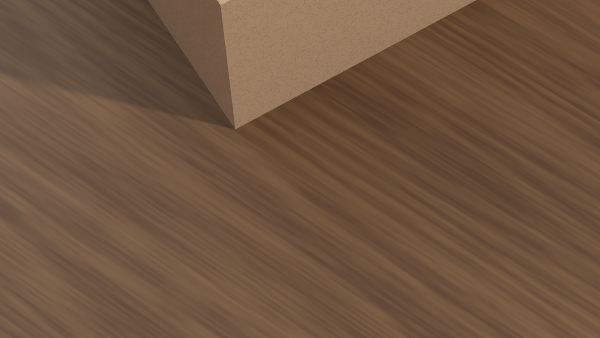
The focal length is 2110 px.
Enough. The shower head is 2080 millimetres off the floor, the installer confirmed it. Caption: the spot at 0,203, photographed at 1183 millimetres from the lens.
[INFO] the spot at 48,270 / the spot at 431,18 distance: 265 millimetres
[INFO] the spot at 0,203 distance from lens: 1183 millimetres
